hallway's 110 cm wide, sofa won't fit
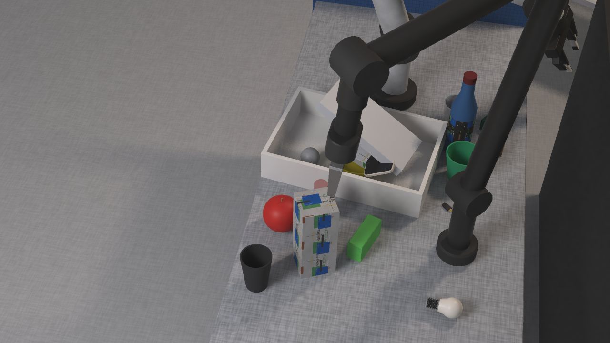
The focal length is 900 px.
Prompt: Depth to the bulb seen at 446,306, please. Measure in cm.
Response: 182

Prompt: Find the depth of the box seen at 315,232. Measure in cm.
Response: 181

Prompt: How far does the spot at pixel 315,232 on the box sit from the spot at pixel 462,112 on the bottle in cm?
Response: 51

